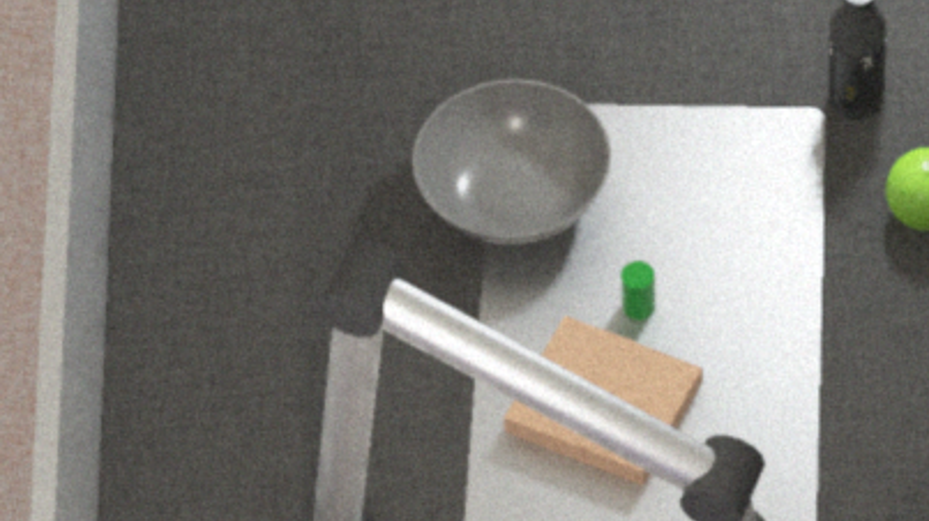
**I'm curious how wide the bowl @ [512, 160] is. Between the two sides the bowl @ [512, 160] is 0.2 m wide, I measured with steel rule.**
0.2 m

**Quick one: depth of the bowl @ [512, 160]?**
about 4.8 m

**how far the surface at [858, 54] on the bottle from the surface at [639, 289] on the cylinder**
about 0.3 m

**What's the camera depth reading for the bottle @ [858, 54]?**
about 4.7 m

